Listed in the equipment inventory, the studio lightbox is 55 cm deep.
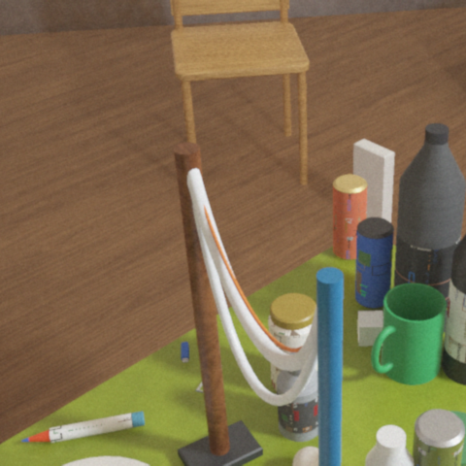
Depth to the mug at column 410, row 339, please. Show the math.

True size ≈ 8.3 cm
Edge pixels: (381, 330), (442, 337)
Apparent size = sqrt((442 - 381)^2 + (337 - 330)^2) = 61 px
Focal length ≈ 820 px
Depth = focal length * true size / apparent size = 820 * 8.3 / 61 = 111.6 cm
